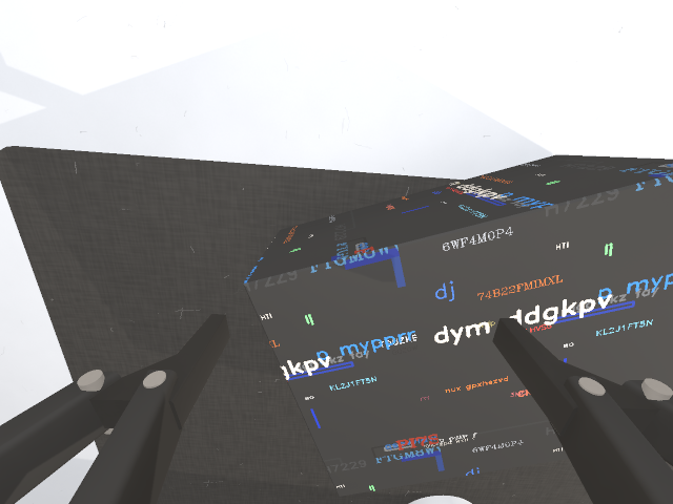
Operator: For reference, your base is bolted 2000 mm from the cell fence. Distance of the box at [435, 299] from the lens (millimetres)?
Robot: 108
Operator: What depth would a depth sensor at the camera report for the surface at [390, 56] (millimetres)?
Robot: 143
